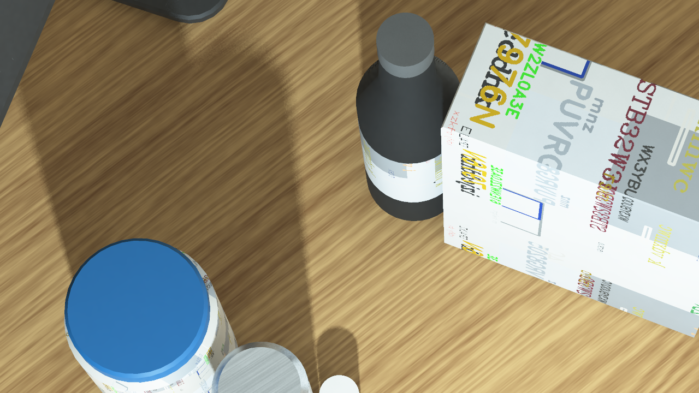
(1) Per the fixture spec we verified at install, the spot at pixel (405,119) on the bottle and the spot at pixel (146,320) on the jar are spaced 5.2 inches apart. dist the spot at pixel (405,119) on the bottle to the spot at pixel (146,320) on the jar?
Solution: 5.2 inches
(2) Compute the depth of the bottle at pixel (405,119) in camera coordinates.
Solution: about 33.5 inches
